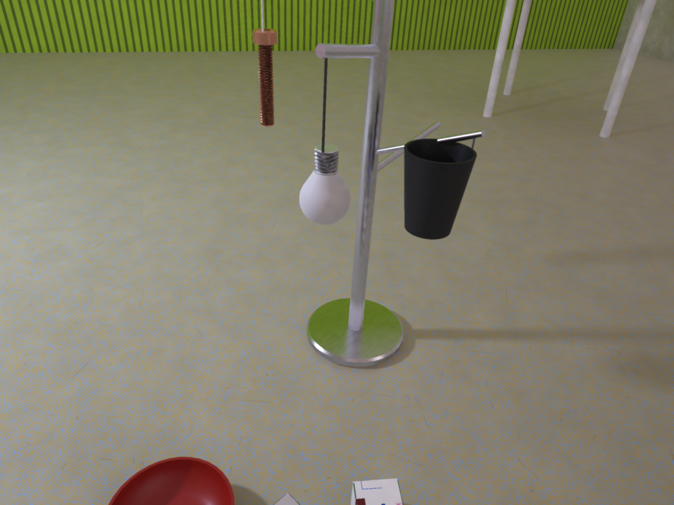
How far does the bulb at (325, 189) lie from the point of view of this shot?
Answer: 51.7cm
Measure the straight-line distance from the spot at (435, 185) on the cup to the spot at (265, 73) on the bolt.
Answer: 31.1cm
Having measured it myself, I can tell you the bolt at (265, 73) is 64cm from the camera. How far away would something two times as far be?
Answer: 128cm
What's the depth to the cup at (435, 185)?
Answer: 46cm
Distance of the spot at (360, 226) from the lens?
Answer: 61.1cm
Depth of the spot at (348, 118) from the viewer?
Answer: 162cm
